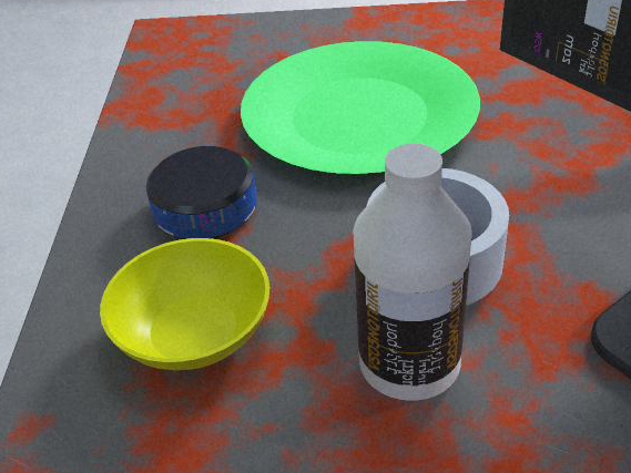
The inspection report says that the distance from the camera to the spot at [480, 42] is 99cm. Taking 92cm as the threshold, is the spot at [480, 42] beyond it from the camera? yes
